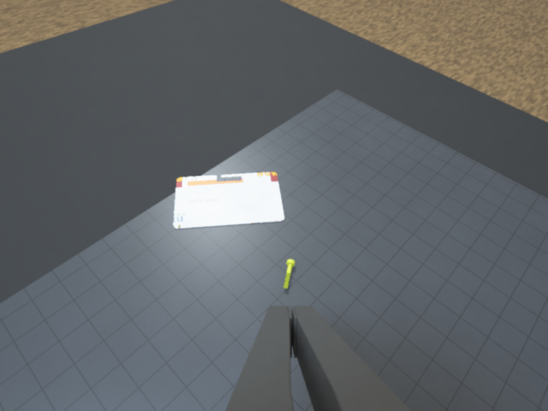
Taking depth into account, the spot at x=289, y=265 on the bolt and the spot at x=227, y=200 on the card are 3.1 inches apart.
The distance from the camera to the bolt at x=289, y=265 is 10.1 inches.
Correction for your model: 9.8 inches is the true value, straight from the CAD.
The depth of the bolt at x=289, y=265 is 9.8 inches.
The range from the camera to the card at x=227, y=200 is 11.3 inches.
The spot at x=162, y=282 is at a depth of 9.5 inches.
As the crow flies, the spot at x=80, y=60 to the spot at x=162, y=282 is 12.6 inches.
